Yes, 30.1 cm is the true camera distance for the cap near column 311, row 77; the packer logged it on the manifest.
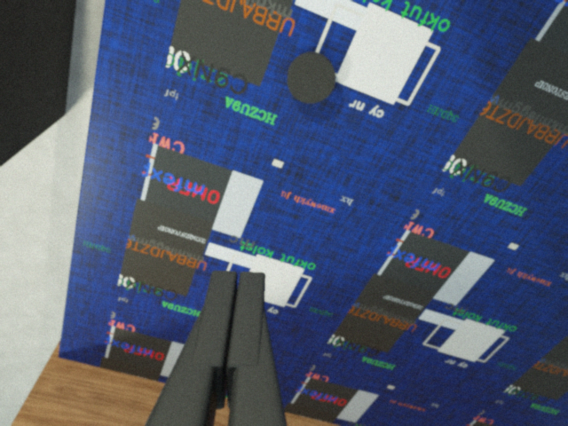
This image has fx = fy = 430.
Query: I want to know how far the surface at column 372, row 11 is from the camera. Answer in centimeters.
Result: 28.4
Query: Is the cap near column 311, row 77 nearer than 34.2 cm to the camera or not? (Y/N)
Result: Y
